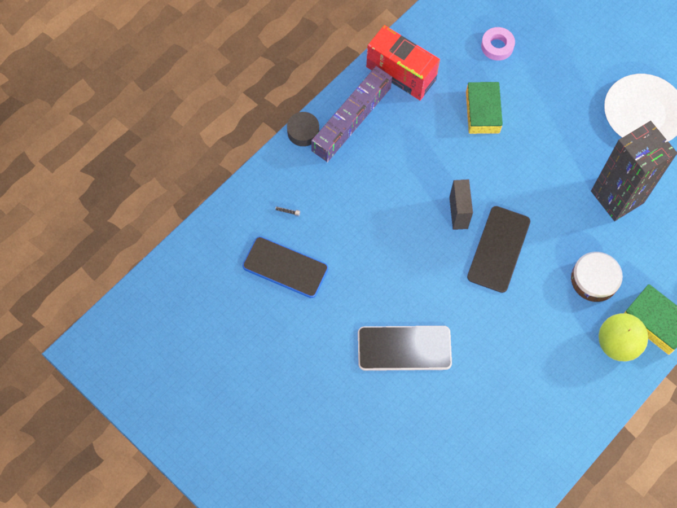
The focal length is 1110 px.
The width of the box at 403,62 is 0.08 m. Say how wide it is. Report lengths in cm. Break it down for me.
Physical span = 8.0 cm (given)
So the width is 8.0 cm.
